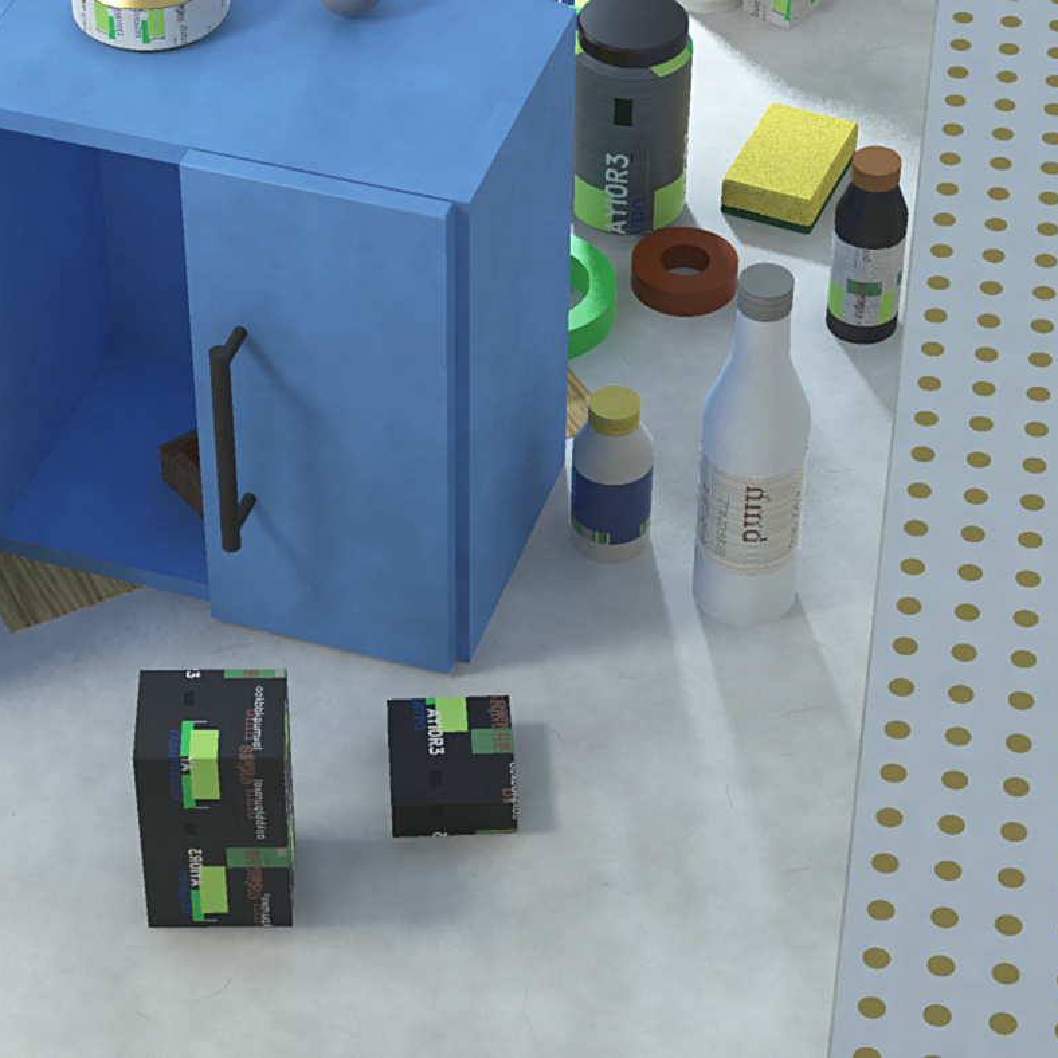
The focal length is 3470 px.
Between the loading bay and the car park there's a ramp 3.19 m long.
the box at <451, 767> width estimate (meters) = 0.07
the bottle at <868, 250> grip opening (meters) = 0.04
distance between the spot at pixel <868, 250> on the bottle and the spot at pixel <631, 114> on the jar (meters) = 0.18
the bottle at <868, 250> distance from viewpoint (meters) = 2.14
